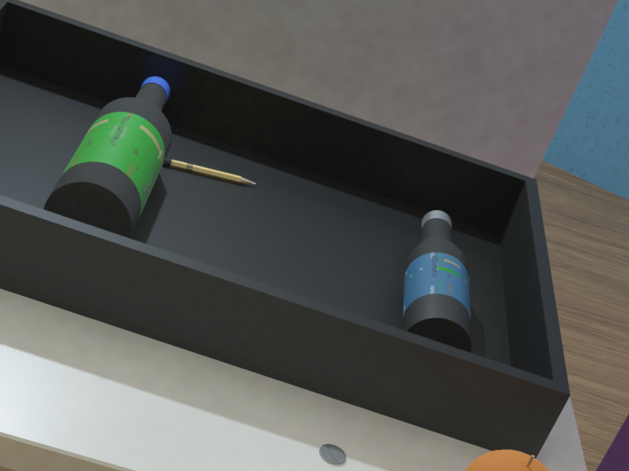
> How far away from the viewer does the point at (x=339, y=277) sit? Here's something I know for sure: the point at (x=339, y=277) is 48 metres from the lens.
That 48 metres doesn't fit this picture. I'd estimate 1.214 metres.
